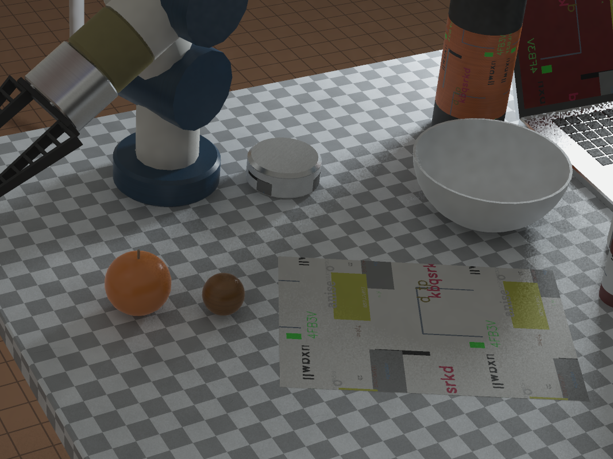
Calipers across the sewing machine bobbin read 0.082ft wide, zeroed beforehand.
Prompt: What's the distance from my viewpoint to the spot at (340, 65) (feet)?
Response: Looks like 10.6ft.

